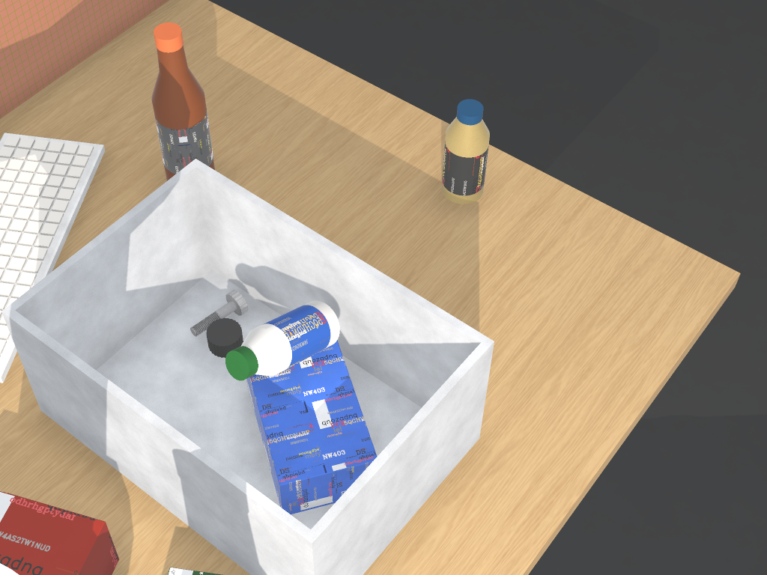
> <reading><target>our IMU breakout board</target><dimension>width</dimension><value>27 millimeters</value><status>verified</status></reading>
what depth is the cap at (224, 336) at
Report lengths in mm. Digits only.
1238
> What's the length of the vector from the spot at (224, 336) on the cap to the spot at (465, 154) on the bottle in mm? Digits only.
352
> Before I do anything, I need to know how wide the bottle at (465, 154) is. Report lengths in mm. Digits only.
50
